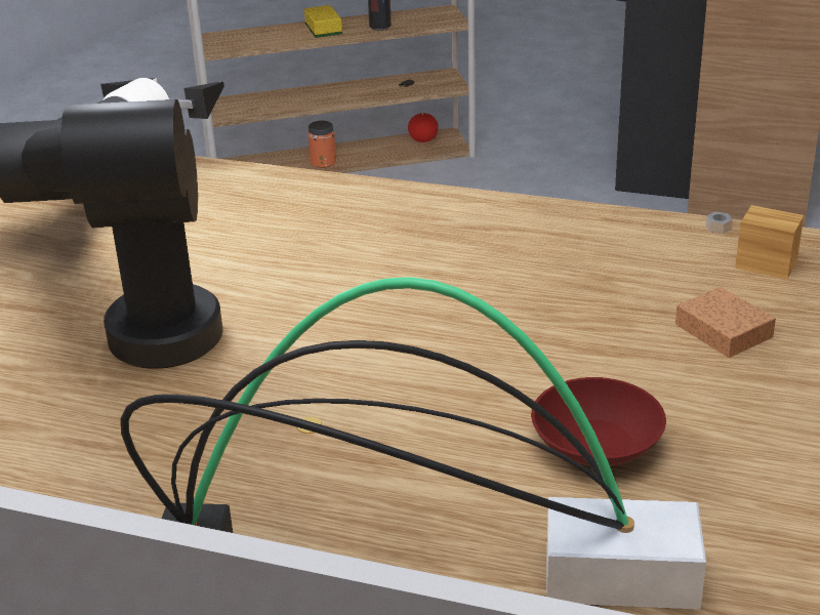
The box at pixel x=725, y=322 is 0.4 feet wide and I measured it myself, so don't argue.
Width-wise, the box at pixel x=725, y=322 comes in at 0.4 feet.
